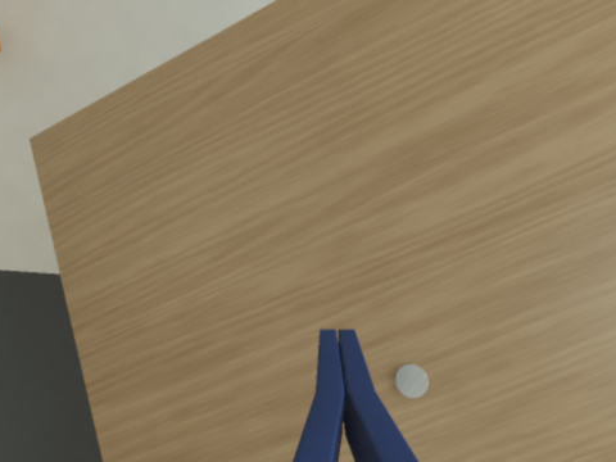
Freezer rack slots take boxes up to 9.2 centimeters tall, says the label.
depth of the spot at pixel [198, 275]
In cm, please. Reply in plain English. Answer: The camera sees the spot at pixel [198, 275] at a depth of 25 centimeters.
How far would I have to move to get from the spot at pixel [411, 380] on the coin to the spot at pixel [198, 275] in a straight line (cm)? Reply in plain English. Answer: Straight-line distance, the spot at pixel [411, 380] on the coin to the spot at pixel [198, 275]: 16.4 centimeters.
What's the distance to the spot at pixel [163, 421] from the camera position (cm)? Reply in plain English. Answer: The z-distance from the camera to the spot at pixel [163, 421] is 23.4 centimeters.
